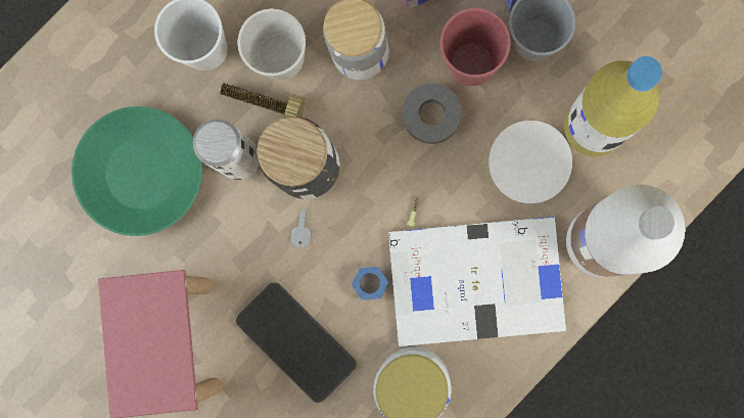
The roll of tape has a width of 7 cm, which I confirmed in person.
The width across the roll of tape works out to 7 cm.
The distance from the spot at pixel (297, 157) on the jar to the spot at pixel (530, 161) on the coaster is 30 cm.
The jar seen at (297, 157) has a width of 8 cm.
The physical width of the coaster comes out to 10 cm.
